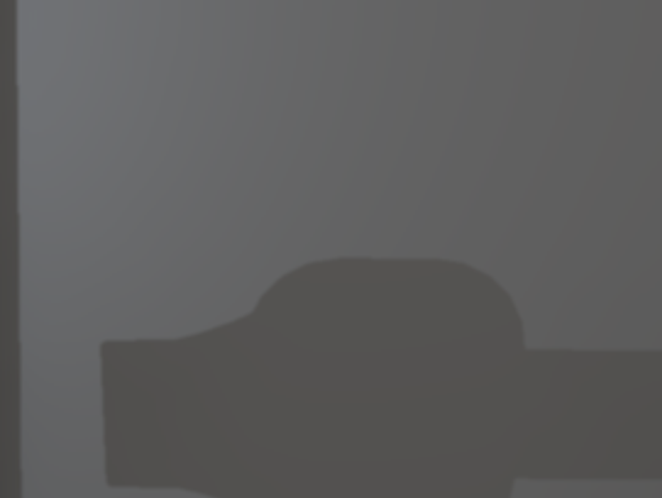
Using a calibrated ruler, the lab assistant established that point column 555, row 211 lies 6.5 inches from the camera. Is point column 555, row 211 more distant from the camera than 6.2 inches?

yes

